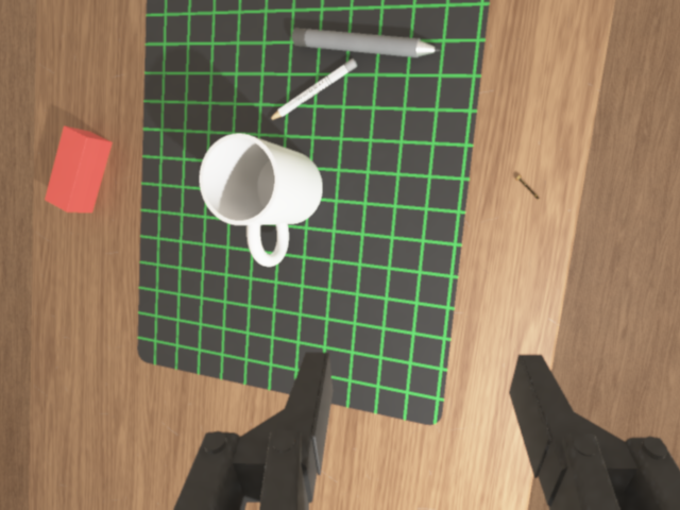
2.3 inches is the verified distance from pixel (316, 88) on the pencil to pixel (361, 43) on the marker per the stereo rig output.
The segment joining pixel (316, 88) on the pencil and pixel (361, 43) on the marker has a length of 2.3 inches.
